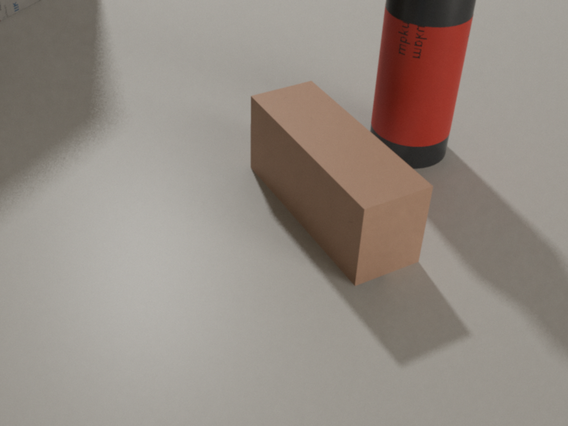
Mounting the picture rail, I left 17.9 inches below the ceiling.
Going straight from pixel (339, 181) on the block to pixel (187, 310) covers 3.5 inches.
